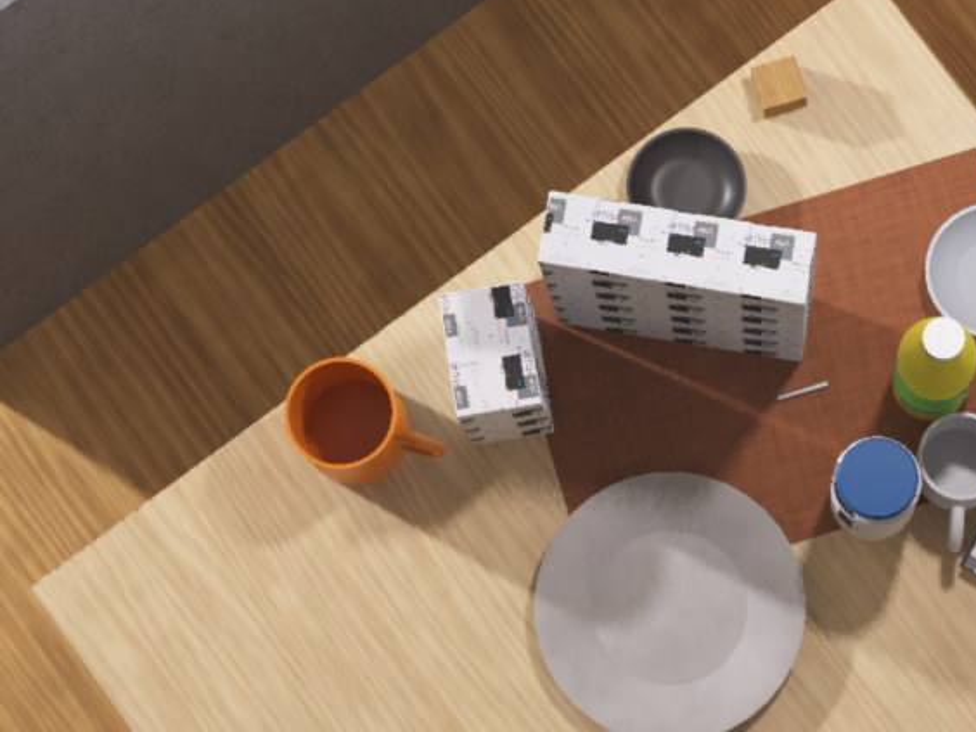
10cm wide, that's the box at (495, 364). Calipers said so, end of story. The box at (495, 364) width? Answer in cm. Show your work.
Physical span ≈ 10.0 cm (given)
There's nothing to calculate: the width is 10.0 cm.
